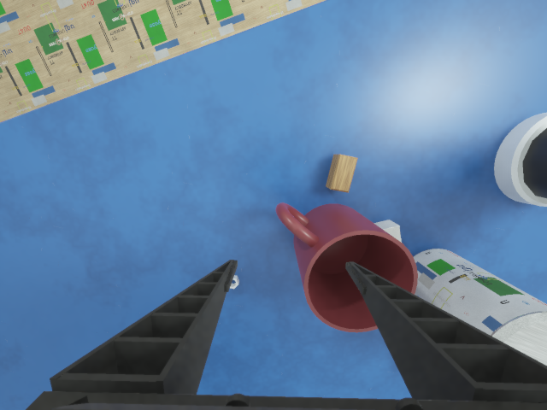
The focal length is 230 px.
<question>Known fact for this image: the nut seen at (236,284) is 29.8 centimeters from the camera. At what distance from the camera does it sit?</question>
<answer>29.8 centimeters.</answer>
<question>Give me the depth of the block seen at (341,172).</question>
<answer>24.8 centimeters.</answer>
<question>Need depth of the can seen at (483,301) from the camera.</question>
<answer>20 centimeters.</answer>
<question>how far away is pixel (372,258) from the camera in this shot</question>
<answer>27.2 centimeters.</answer>
